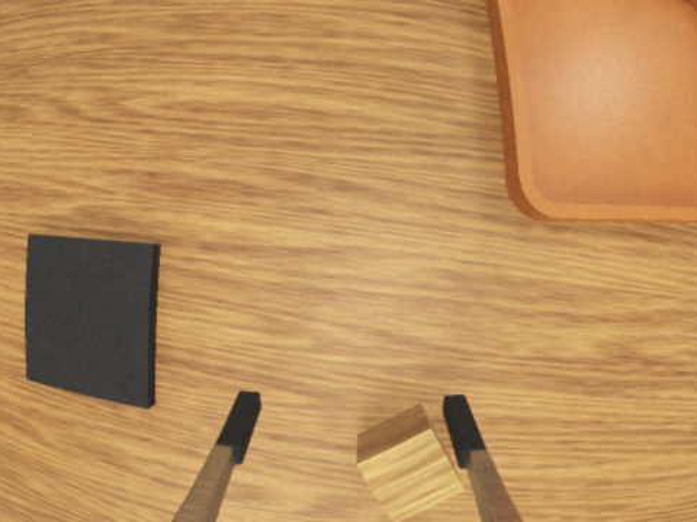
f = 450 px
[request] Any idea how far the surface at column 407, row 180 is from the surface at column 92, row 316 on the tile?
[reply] About 161 mm.
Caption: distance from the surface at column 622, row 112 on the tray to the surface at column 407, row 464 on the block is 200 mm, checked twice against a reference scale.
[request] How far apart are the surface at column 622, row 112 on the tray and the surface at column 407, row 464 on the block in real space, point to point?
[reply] 200 mm.
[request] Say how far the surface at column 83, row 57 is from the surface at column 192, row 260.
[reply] About 139 mm.
